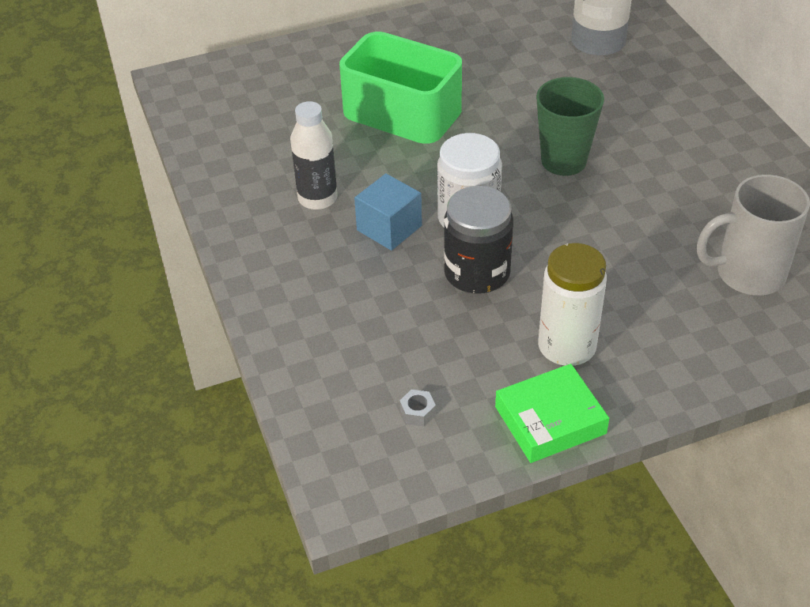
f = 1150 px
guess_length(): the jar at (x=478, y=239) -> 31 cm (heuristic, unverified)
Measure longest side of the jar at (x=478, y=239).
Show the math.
Distance ≈ 126.4 cm
Endpoints: (478, 186), (478, 292)
Apparent span = 292 - 186 = 106 px
Actual span = distance × apparent span / focal length = 126.4 × 106 / 1150 = 11.7 cm
